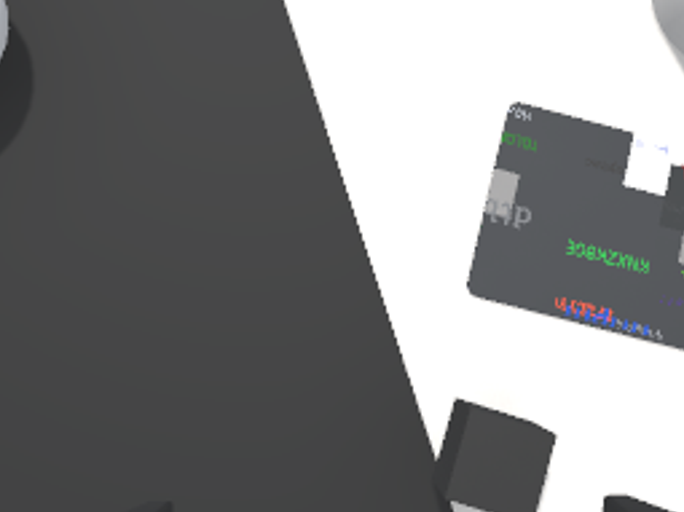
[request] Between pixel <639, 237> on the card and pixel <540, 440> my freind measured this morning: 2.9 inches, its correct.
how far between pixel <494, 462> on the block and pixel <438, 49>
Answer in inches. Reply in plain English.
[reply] It comes to 4.9 inches.
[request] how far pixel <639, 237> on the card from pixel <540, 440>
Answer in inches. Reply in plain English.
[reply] It's 2.9 inches, as stated.
